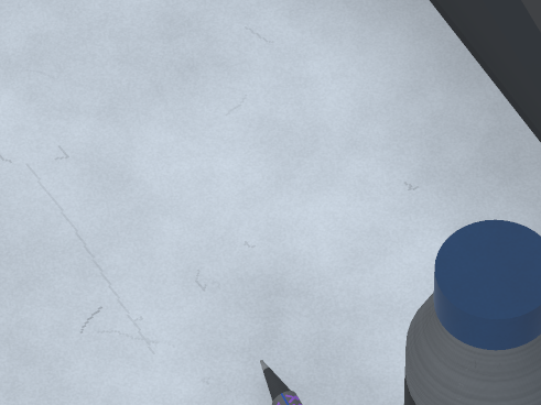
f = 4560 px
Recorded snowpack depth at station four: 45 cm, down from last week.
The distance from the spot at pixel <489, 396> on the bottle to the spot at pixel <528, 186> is 14.9 cm.
